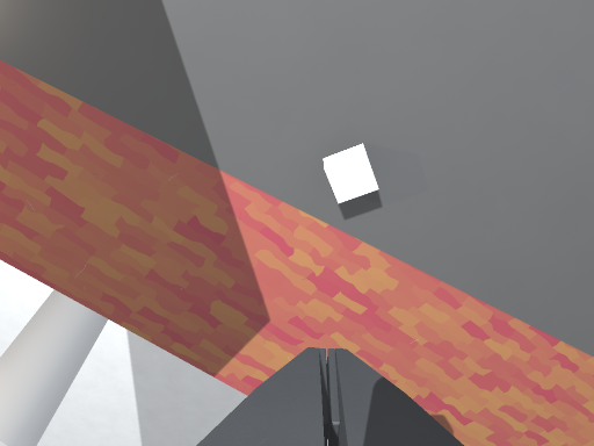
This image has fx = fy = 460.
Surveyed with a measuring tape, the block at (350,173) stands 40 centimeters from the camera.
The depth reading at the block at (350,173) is 40 centimeters.
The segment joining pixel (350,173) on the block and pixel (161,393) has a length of 219.6 centimeters.
